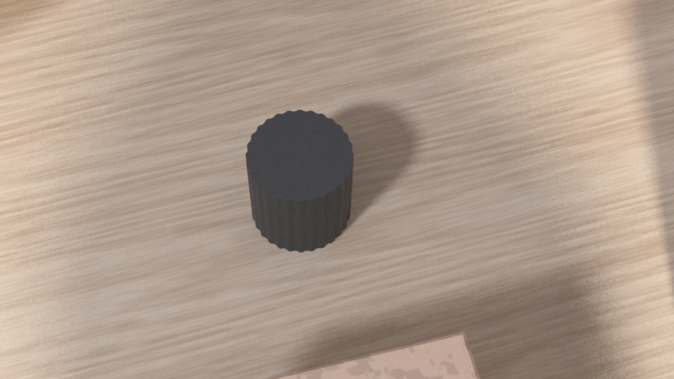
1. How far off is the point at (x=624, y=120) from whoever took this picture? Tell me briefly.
306 mm from the camera.
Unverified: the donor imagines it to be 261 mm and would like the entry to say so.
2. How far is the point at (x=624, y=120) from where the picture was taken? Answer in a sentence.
I'd say 306 mm.
